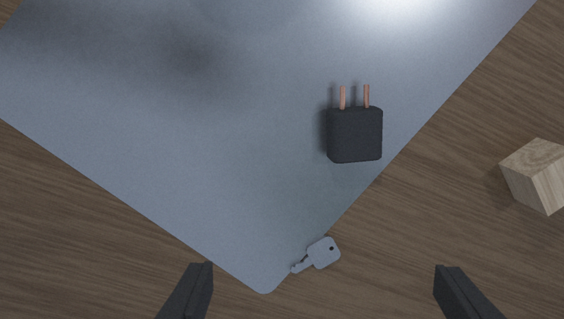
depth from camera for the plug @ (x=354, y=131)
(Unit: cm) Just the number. 33.6
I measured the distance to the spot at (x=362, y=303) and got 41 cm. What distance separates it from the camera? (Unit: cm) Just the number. 41
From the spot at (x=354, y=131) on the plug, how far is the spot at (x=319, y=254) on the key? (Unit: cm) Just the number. 11.6
